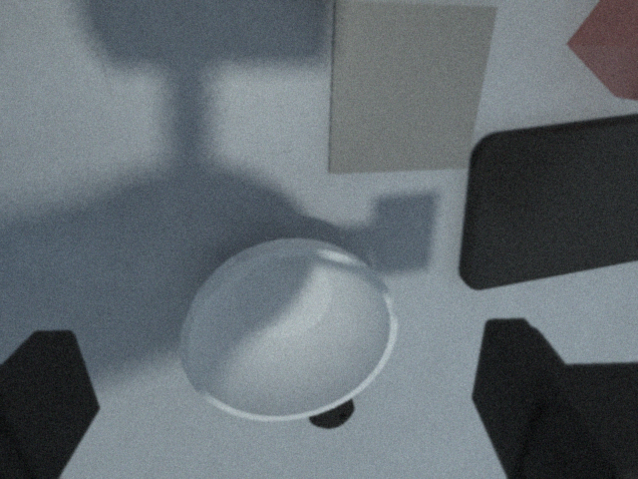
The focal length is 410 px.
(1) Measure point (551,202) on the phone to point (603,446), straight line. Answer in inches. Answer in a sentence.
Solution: The vector from point (551,202) on the phone to point (603,446) has a length of 5.5 inches.
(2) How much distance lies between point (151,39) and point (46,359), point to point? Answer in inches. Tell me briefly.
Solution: As the crow flies, point (151,39) to point (46,359) is 3.8 inches.
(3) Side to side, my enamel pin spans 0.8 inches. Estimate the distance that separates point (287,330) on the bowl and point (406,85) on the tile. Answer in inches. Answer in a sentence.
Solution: In the real scene, point (287,330) on the bowl and point (406,85) on the tile are separated by 4.5 inches, point to point.
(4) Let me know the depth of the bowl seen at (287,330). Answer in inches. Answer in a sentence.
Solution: Relative to the camera, the bowl seen at (287,330) sits at a depth of 7.4 inches.
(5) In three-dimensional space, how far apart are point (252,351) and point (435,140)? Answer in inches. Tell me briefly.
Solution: Point (252,351) and point (435,140) are 4.6 inches apart.
